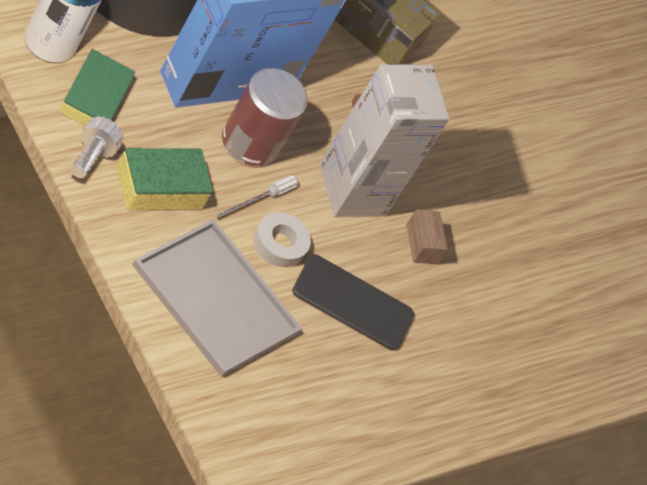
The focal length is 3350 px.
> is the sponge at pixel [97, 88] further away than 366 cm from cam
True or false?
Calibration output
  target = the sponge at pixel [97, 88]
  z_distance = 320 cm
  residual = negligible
false
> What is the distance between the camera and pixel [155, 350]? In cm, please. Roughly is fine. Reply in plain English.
It's 308 cm away.
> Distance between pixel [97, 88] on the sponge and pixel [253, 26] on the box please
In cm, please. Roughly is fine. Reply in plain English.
I get 16 cm.
